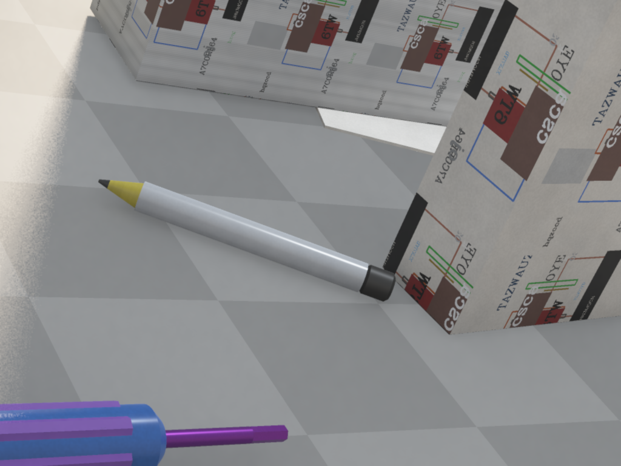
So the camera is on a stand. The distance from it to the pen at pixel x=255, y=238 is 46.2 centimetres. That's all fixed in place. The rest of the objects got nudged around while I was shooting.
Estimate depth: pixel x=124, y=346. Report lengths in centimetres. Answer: approximately 39.4 centimetres
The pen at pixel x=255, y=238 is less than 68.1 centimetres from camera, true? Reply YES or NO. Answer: YES
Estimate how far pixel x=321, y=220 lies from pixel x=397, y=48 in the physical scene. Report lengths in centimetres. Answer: approximately 12.2 centimetres
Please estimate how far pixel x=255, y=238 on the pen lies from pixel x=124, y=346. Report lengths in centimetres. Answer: approximately 8.3 centimetres
